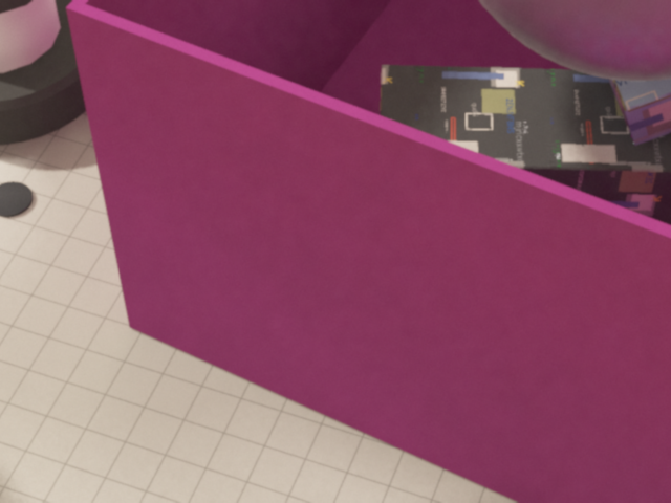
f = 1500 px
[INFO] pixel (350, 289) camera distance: 658mm
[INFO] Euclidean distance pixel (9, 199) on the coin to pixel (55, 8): 116mm
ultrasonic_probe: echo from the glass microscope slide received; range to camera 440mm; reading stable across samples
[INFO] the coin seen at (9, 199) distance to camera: 841mm
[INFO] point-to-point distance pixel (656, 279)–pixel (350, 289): 154mm
